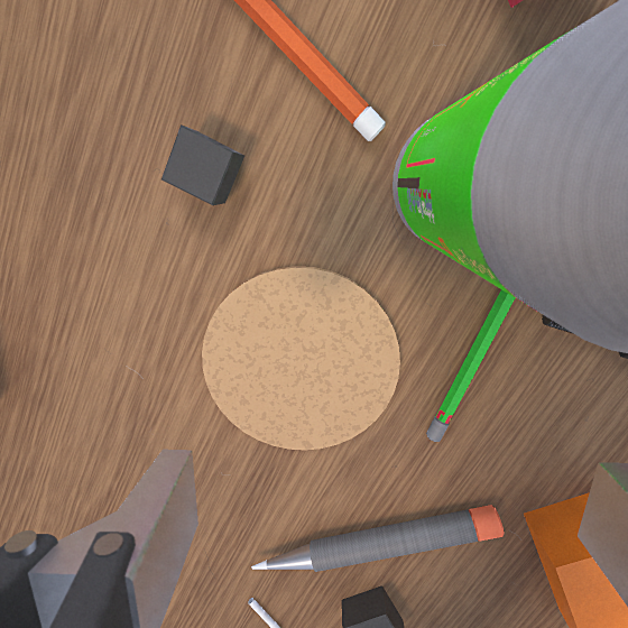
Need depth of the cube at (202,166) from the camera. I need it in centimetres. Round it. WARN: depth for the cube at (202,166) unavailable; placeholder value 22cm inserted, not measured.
around 17cm
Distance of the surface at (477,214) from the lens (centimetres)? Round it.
around 8cm
